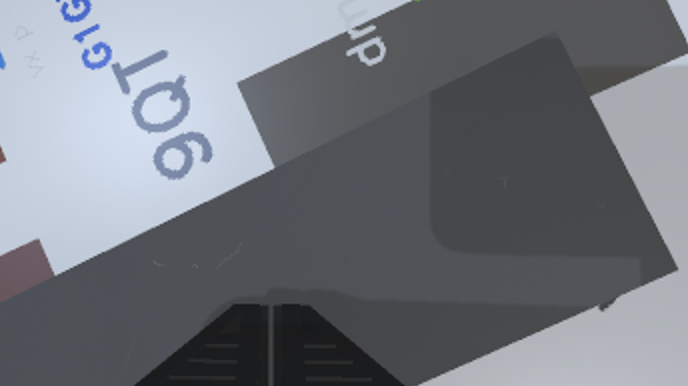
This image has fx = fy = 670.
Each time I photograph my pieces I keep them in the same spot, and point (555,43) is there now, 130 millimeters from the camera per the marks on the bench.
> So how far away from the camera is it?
130 millimeters
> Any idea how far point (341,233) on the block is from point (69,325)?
58 millimeters
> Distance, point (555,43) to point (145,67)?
108 millimeters
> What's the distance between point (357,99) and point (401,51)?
17 millimeters
